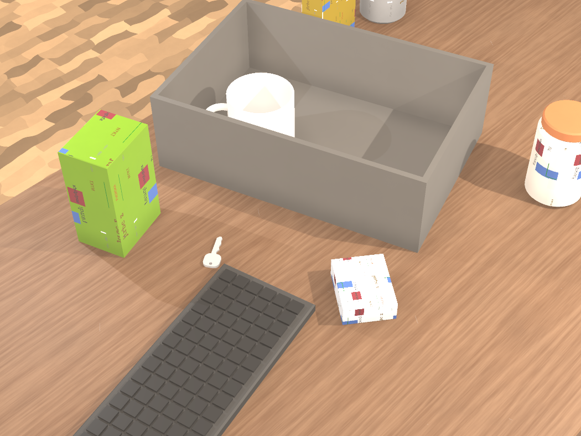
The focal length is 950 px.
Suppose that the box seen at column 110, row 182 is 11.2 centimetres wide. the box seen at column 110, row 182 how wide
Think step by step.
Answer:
Actual size = 11.2 cm (your figure)
So the width is 11.2 cm.
